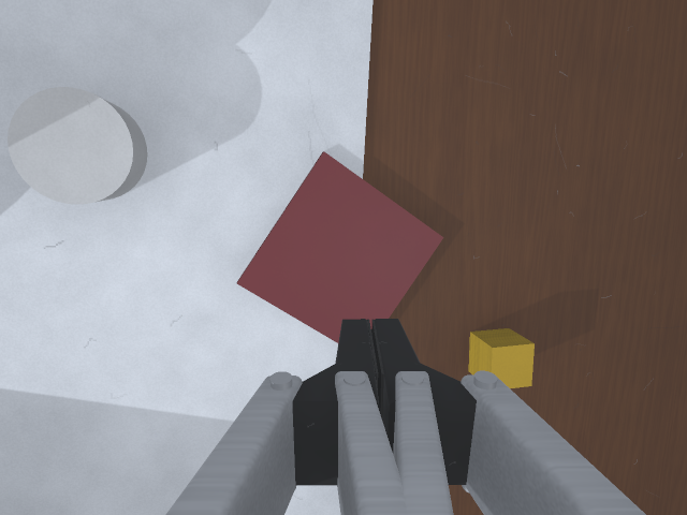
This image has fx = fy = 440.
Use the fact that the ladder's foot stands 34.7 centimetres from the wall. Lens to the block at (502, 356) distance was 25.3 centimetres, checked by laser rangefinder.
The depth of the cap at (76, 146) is 18.5 centimetres.
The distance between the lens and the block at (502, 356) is 25.3 centimetres.
